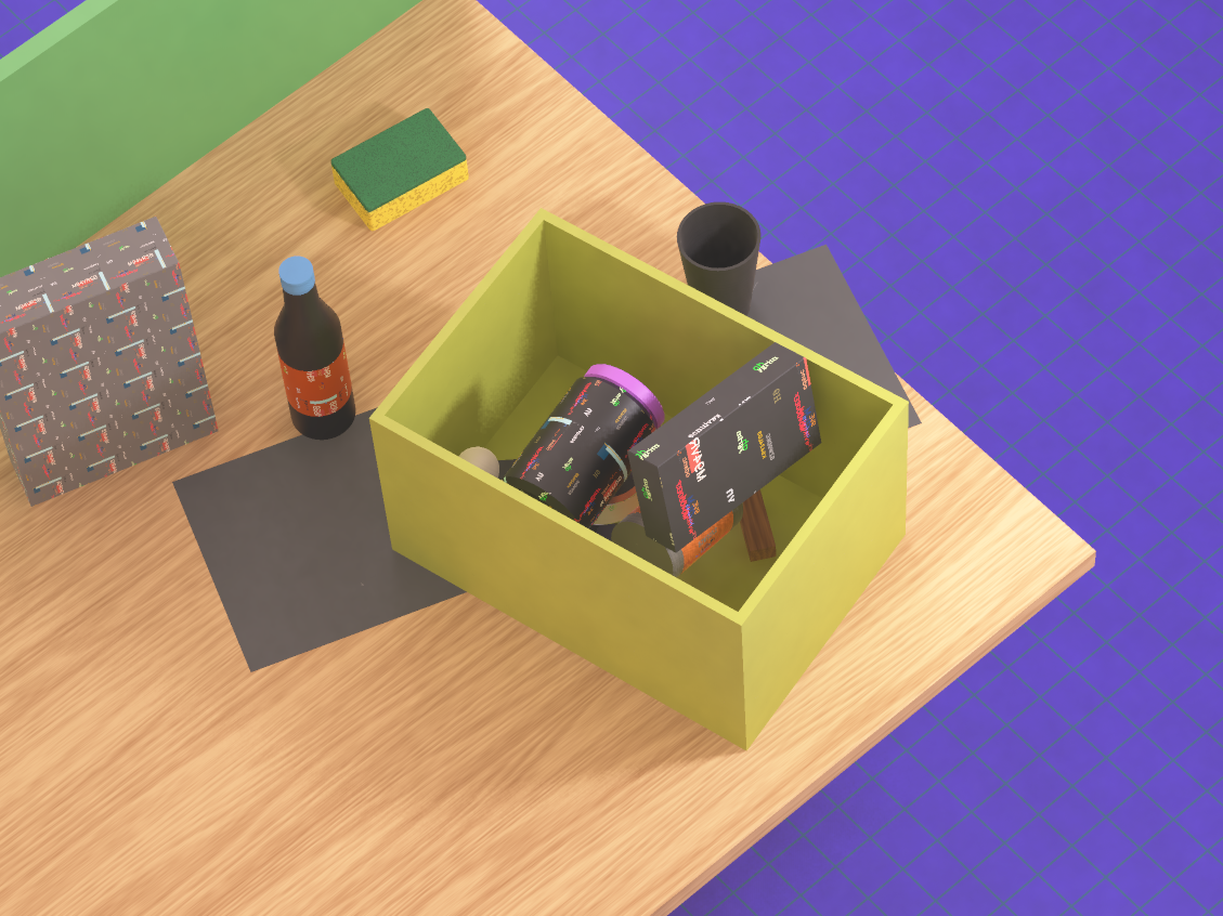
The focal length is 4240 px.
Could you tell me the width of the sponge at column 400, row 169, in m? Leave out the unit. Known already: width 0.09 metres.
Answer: 0.09
